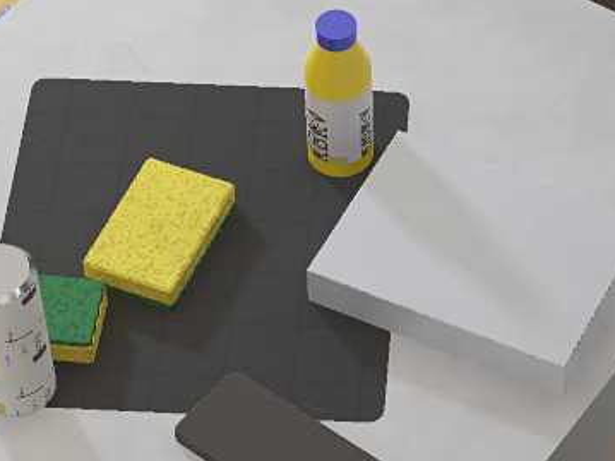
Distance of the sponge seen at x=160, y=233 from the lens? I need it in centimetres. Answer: 195cm
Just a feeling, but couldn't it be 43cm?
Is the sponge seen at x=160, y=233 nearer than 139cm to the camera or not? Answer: nope
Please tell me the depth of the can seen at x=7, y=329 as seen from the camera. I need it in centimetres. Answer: 180cm
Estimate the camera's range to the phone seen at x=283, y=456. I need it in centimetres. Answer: 184cm
